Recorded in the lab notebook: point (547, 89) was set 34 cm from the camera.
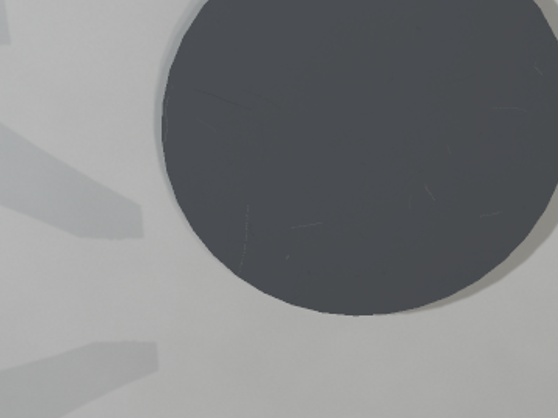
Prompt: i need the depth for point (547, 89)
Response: From what you told me, 34 cm.

